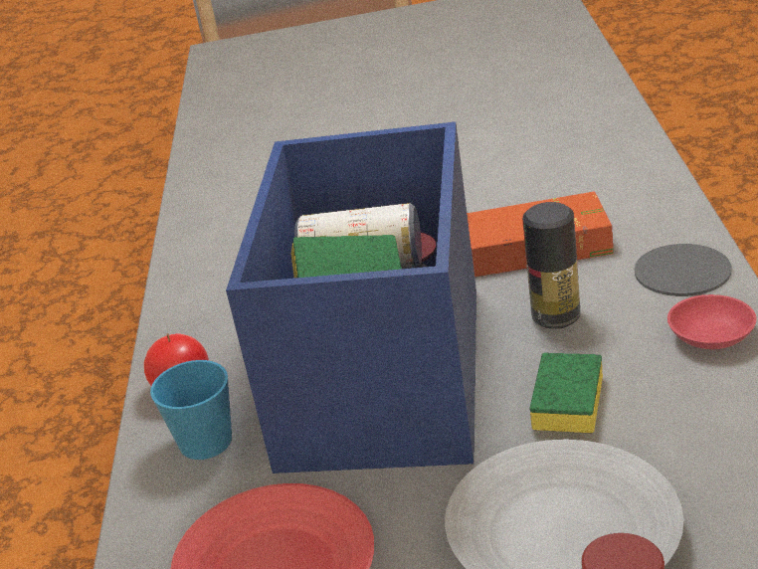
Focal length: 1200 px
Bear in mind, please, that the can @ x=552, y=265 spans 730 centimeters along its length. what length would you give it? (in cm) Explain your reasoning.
730 centimeters can't be right, so I'll go by the picture.
Depth ≈ 127.7 cm
Opposite edges: (546, 202), (558, 328)
Size in pixels = √((558 - 546)² + (328 - 202)²) = 127 px
Physical size = depth × size in pixels / focal length = 127.7 × 127 / 1200 = 13.5 cm
